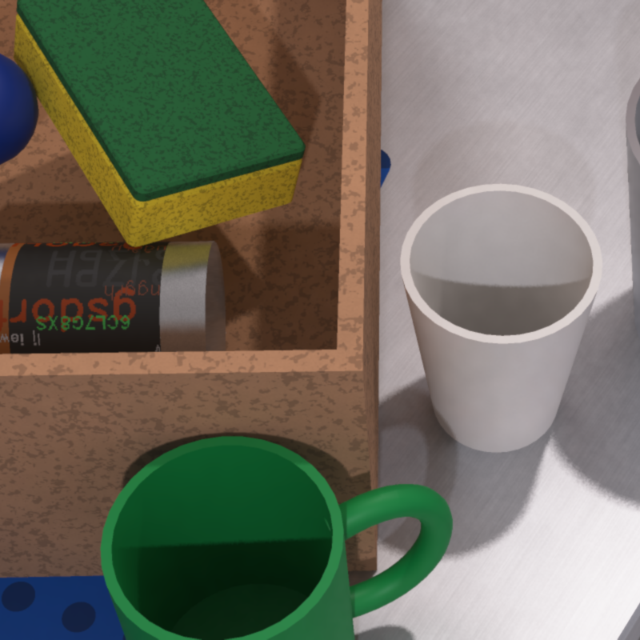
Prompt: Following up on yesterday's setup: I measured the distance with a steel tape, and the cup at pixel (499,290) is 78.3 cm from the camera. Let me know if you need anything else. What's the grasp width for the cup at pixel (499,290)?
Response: around 8 cm

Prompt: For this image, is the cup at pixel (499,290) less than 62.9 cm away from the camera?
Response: no

